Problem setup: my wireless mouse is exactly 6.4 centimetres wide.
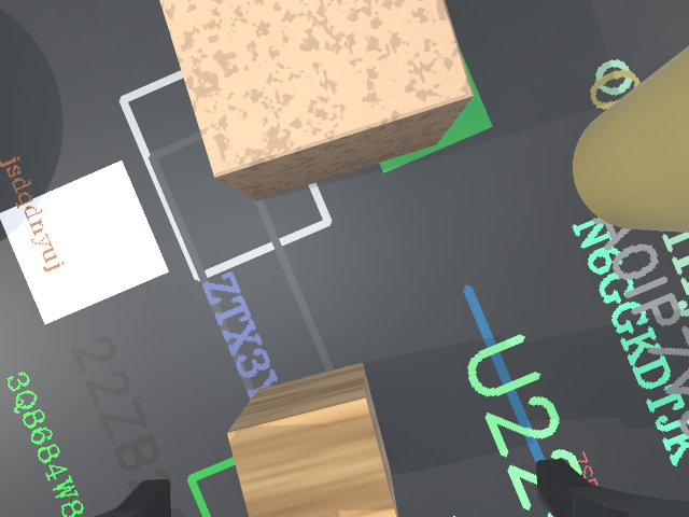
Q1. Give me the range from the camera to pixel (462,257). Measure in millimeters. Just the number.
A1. 164

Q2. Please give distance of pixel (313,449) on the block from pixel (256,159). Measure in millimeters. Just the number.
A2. 82

